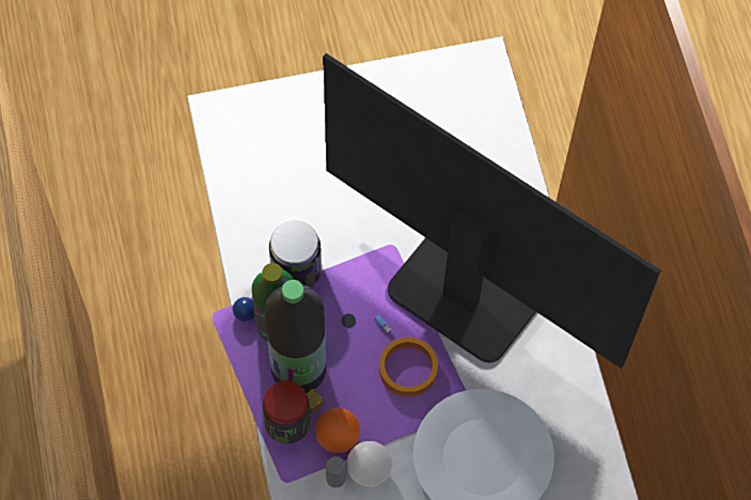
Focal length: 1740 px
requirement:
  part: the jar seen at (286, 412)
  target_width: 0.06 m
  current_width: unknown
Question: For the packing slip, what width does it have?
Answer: Approx. 0.07 m.

